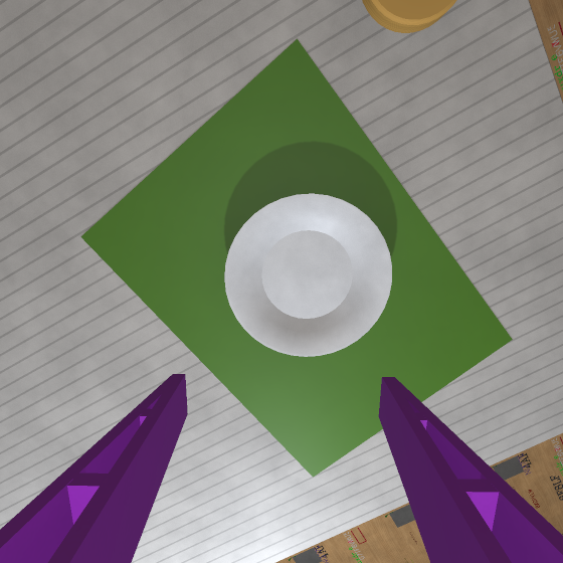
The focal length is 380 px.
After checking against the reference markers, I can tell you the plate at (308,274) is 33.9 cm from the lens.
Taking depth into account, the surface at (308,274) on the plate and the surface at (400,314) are 9.6 cm apart.
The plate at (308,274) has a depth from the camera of 33.9 cm.
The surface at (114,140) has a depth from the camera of 31.2 cm.
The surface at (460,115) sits 31.1 cm from the camera.
